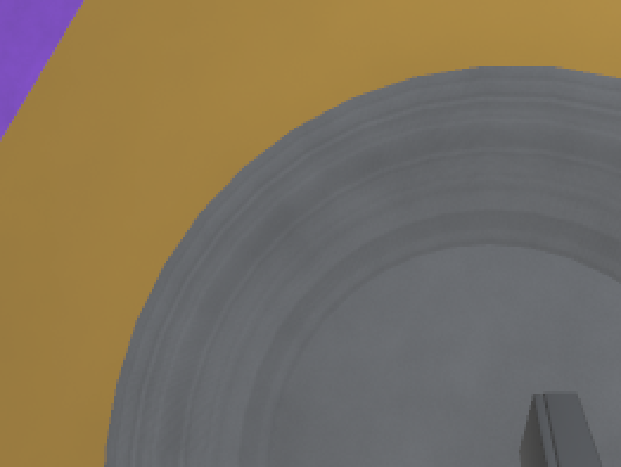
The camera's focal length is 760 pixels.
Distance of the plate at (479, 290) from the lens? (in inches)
9.3
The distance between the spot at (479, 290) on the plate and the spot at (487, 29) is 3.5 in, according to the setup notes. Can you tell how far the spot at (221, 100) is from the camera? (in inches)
11.5
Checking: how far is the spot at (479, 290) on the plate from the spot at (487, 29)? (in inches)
3.5
